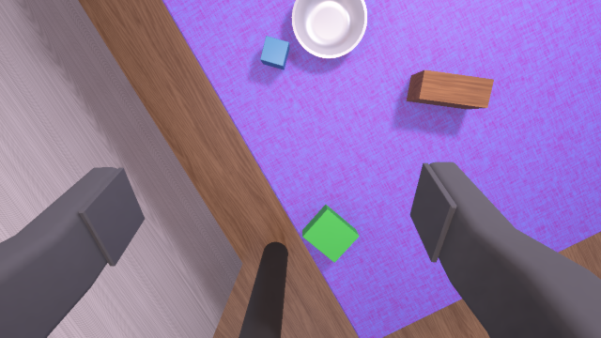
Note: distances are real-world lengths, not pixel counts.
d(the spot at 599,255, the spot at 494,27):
118.8 cm.
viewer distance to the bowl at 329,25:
35.4 cm.
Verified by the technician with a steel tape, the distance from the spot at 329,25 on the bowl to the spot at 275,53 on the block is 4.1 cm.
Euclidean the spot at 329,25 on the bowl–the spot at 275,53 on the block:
4.1 cm.
